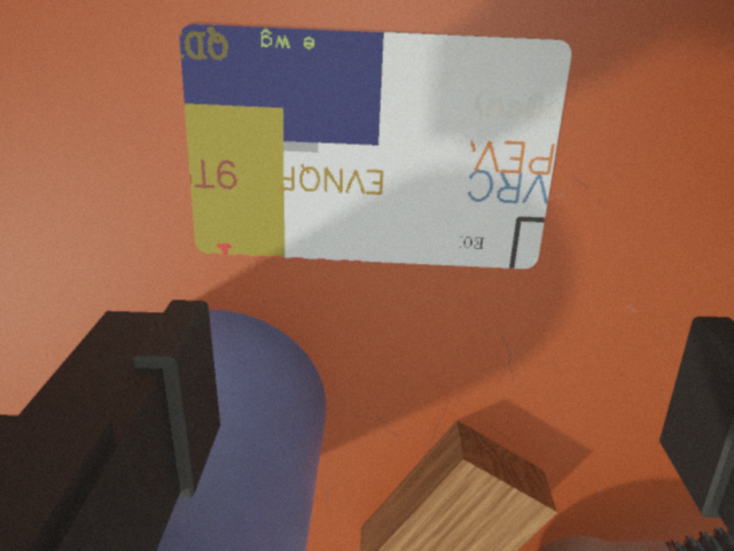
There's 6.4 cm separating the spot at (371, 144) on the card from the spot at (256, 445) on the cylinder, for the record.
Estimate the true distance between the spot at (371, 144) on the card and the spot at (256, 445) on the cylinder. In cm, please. 6.4
